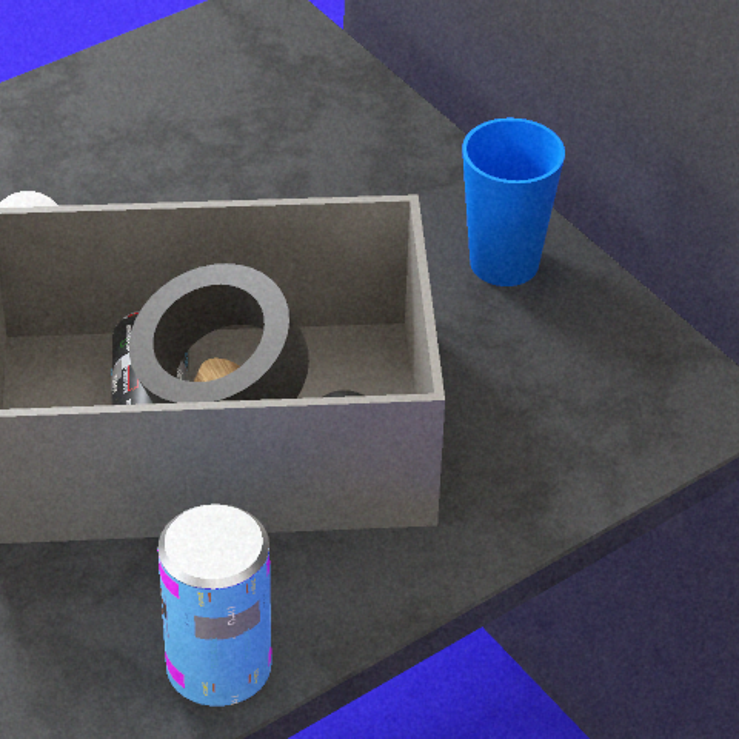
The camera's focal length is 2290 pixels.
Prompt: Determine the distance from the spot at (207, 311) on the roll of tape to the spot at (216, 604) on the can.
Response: 26 centimetres.

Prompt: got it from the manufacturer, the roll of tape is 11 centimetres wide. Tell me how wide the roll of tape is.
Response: 11 centimetres.

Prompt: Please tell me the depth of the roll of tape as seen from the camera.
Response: 150 centimetres.

